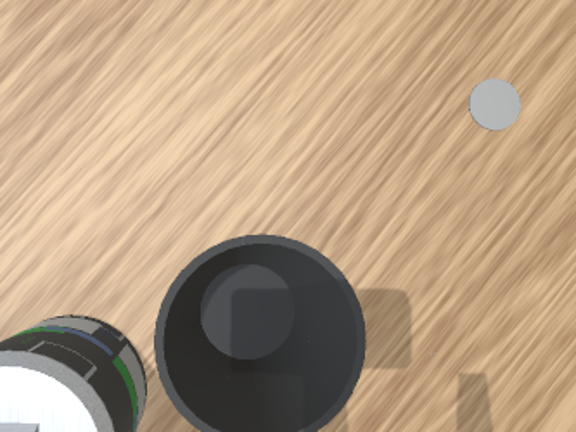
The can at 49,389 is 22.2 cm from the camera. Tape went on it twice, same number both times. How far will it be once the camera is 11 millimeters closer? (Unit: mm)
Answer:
It works out to 211 millimeters.
